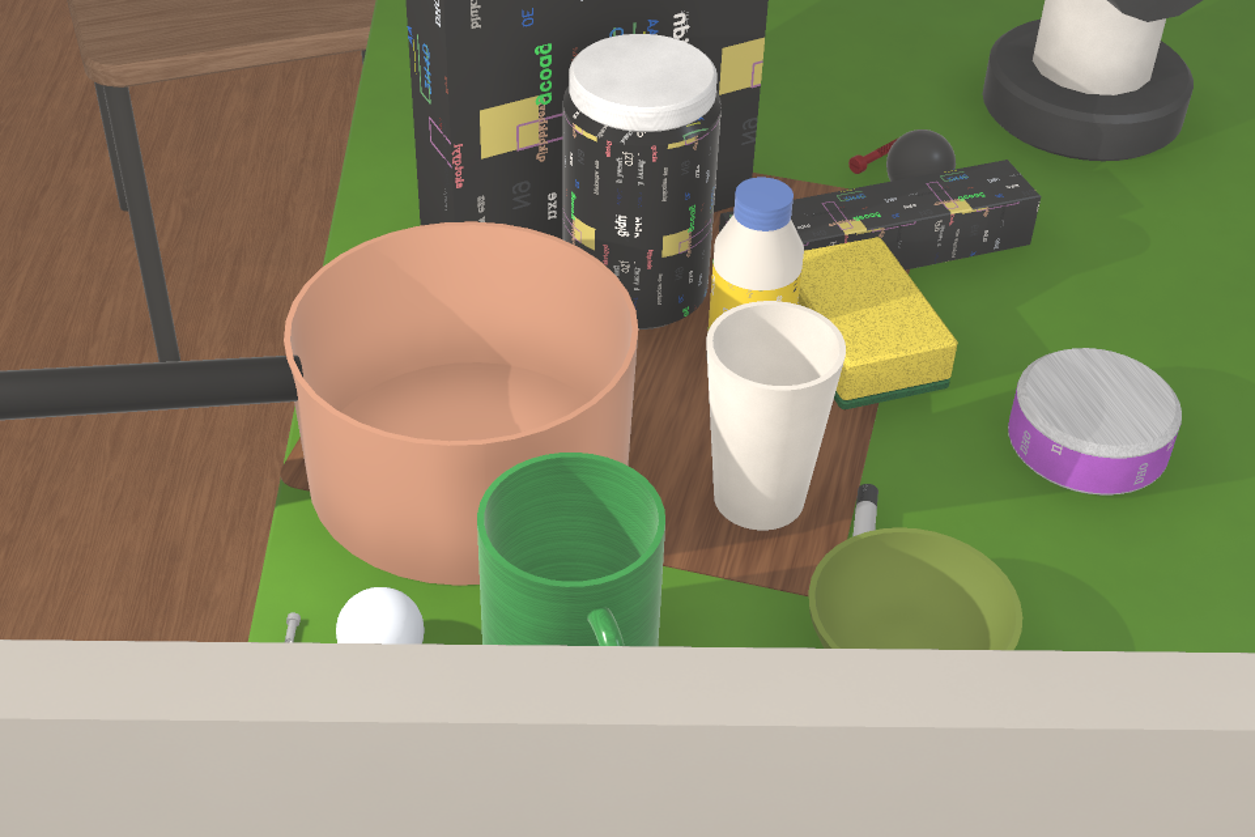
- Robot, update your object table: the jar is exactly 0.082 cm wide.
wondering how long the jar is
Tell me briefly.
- Approximately 0.162 metres.
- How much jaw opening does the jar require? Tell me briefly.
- Roughly 0.082 metres. The 0.082 cm figure must have the wrong number or unit.
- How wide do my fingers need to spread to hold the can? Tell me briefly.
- About 0.083 metres across.
